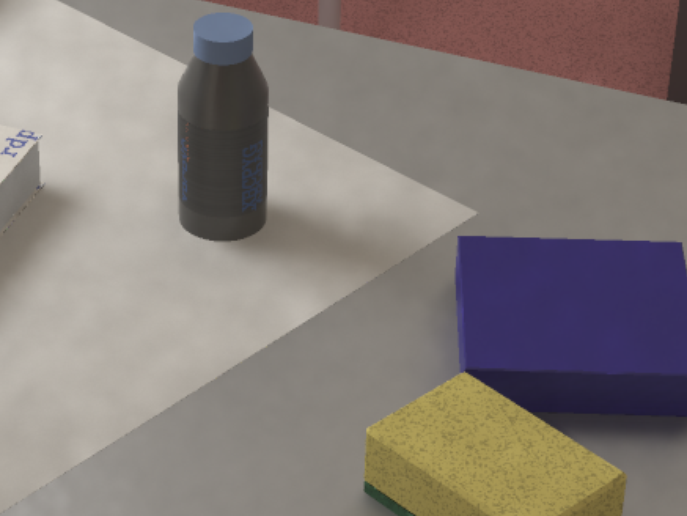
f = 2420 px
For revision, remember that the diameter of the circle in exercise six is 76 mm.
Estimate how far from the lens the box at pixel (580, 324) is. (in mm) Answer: 1164 mm.
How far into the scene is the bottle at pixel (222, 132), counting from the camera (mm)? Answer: 1219 mm.
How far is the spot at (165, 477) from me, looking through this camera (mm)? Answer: 1101 mm.
